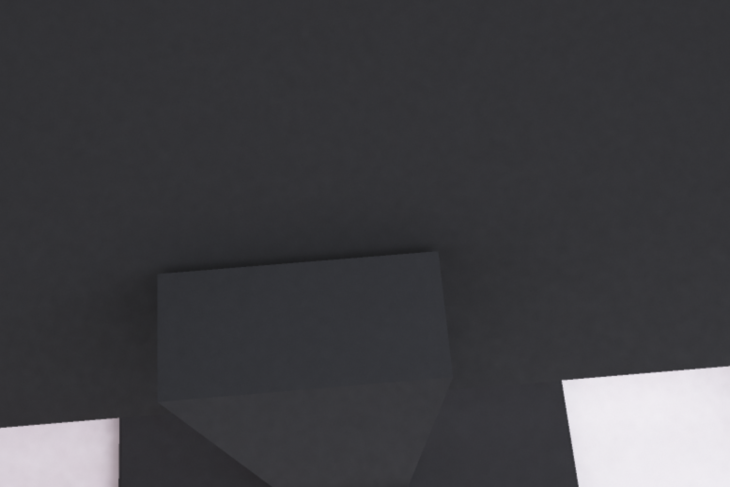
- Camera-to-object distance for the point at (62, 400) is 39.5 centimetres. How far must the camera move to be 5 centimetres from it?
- 34.5 centimetres
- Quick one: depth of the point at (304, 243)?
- 23 centimetres
